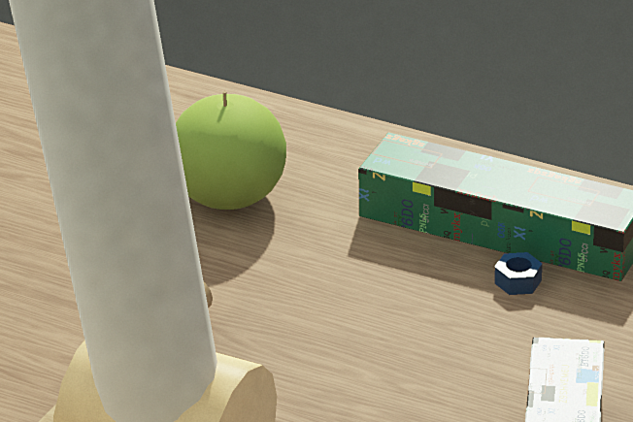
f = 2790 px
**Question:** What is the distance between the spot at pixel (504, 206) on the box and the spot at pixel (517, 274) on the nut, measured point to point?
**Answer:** about 5cm

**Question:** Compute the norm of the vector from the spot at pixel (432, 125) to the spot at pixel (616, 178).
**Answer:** about 26cm

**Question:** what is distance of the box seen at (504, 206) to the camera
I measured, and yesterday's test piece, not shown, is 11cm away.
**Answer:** about 175cm

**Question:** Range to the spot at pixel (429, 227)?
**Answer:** about 178cm

